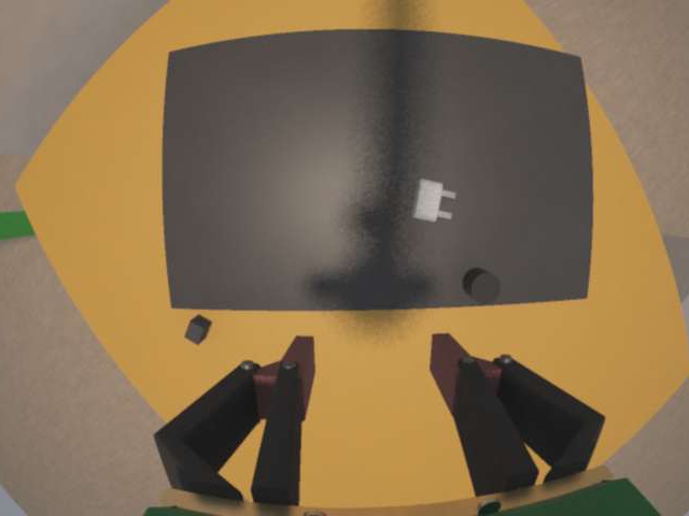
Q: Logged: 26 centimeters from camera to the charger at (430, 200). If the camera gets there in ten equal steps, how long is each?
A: 2.6 centimeters
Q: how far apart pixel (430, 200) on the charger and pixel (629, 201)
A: about 22.9 centimeters
